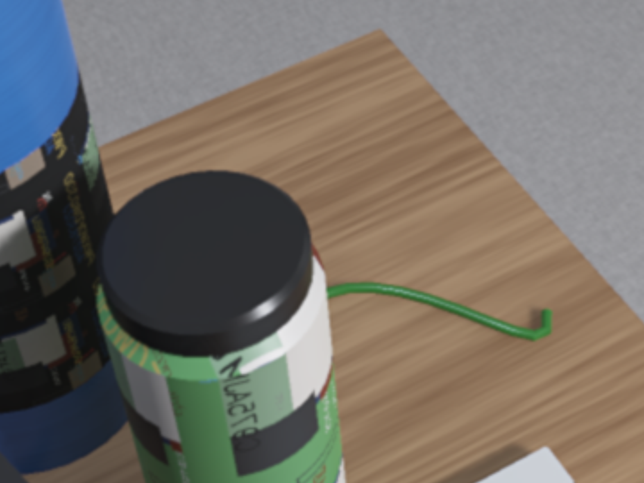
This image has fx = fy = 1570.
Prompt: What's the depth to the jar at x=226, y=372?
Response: 18 inches

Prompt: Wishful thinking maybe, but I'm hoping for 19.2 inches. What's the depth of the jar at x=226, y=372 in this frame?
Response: 18 inches

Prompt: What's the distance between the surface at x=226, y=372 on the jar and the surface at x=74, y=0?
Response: 70.9 inches

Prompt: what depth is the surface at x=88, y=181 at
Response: 20.5 inches

